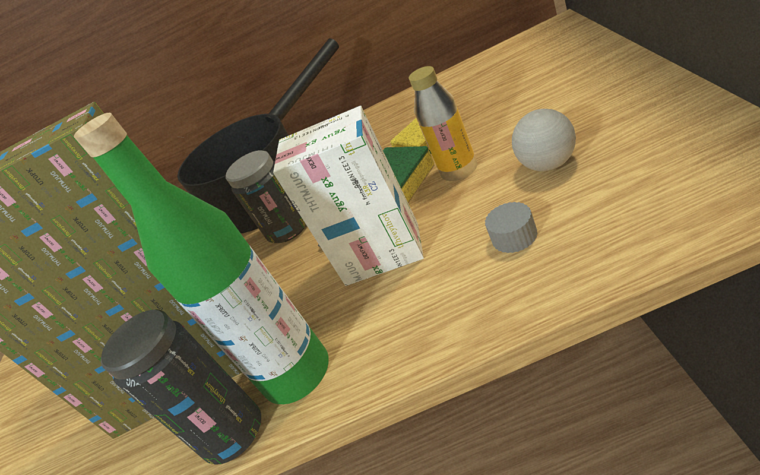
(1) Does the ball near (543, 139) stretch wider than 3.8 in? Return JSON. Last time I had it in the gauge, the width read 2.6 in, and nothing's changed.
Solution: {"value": false}
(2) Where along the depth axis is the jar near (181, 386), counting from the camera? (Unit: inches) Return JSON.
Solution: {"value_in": 18.3}
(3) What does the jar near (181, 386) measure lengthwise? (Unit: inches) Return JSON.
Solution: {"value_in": 6.1}
